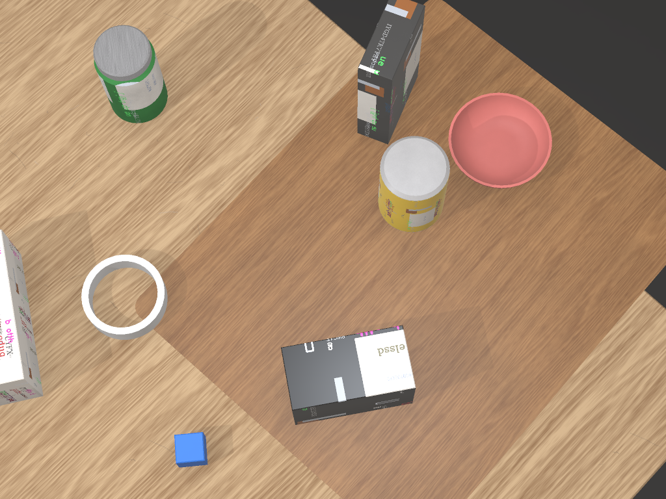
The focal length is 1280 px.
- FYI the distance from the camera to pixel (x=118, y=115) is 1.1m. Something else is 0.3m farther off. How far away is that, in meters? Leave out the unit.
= 1.4
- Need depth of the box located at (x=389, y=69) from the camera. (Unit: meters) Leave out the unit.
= 0.98
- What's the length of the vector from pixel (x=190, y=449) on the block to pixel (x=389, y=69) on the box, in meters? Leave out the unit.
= 0.33
